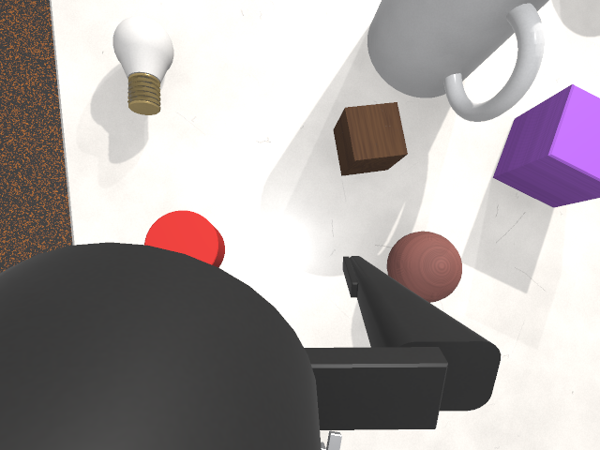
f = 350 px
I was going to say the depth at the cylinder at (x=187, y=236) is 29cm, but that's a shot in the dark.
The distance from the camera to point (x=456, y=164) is 23cm.
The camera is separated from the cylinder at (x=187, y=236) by 17cm.
